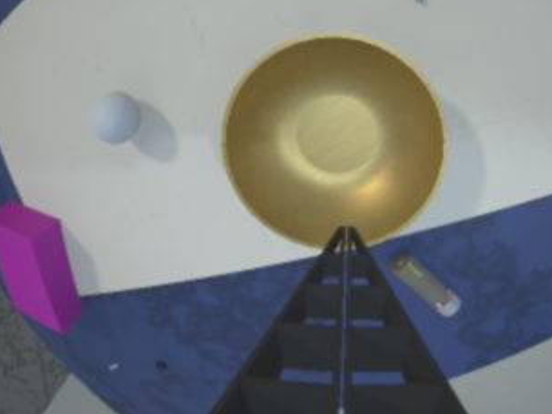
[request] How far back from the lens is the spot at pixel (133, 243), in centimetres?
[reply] Close to 32.1 centimeters.
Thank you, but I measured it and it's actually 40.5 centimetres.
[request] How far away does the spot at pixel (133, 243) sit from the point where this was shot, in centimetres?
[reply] The answer is 40.5 centimeters.
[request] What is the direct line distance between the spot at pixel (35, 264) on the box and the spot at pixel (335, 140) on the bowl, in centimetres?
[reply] Straight line: 40.9 centimeters.
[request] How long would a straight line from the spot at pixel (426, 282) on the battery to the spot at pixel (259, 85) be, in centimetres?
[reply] It comes to 23.8 centimeters.
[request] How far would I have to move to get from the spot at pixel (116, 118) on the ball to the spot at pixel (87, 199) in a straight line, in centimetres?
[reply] Straight line: 15.7 centimeters.
